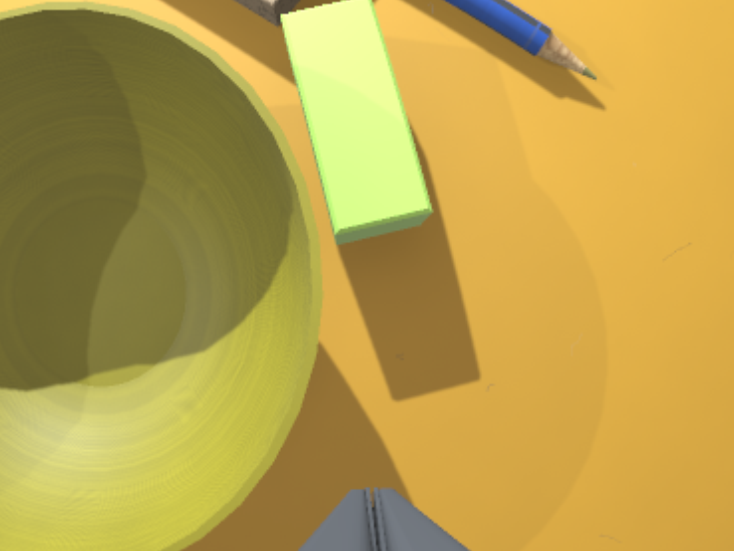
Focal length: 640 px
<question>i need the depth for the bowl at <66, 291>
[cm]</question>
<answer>25cm</answer>
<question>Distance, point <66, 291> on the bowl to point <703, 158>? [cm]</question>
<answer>29cm</answer>
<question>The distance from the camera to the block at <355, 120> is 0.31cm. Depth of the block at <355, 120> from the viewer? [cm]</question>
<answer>0.31cm can't be right. It looks like about 22cm.</answer>
